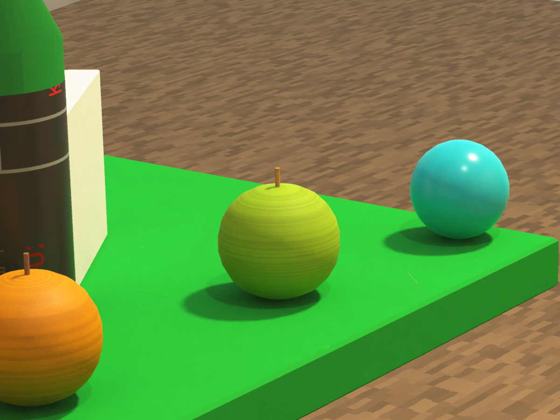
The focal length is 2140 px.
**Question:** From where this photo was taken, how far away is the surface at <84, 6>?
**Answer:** 606cm

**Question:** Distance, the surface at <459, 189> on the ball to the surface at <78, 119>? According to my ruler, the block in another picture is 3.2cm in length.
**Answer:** 21.6cm

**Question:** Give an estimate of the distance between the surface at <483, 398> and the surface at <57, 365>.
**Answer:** 216.8cm

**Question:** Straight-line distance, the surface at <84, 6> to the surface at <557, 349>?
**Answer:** 305.4cm

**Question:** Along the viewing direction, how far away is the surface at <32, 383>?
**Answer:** 96.5cm

